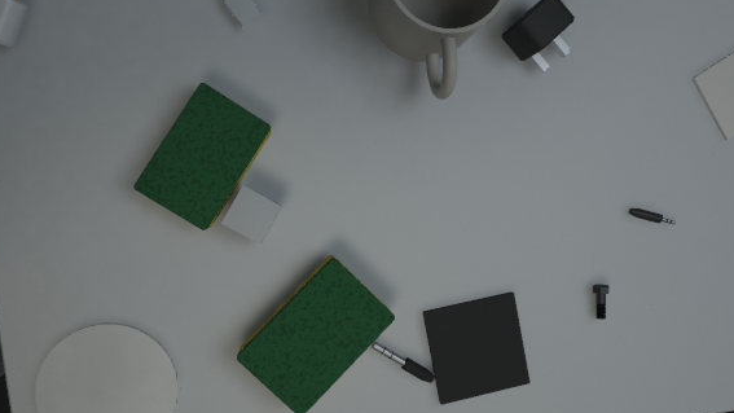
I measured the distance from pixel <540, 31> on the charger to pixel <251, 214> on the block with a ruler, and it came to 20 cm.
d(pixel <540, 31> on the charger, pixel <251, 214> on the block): 20 cm
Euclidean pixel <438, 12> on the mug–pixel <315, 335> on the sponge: 21.4 cm
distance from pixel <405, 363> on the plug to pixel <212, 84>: 20.9 cm
